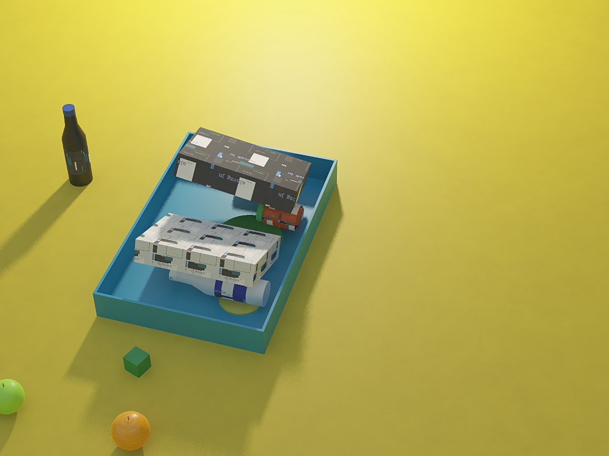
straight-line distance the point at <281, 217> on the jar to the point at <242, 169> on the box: 0.5 ft
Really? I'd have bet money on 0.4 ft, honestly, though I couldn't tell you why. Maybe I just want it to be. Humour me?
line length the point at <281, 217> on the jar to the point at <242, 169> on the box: 0.5 ft
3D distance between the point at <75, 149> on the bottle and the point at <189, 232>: 1.4 ft
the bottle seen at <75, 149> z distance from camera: 9.4 ft
